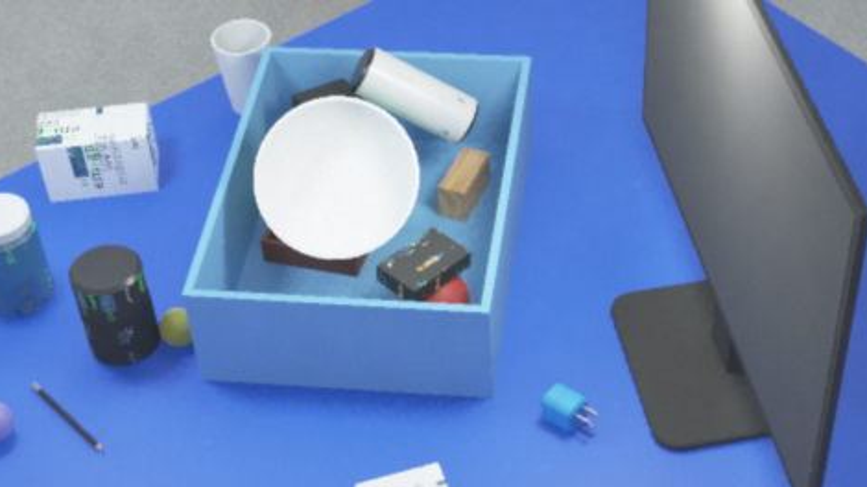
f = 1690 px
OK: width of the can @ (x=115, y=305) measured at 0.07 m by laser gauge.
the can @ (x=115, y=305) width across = 0.07 m
